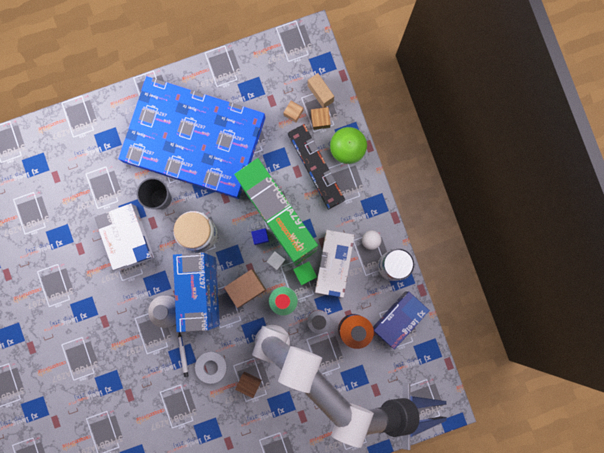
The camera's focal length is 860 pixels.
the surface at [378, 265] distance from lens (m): 1.88
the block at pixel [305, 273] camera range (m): 1.87
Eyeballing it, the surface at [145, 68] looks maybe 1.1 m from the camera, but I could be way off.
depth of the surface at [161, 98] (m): 1.89
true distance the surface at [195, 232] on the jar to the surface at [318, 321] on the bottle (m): 0.32
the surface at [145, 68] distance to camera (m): 2.68
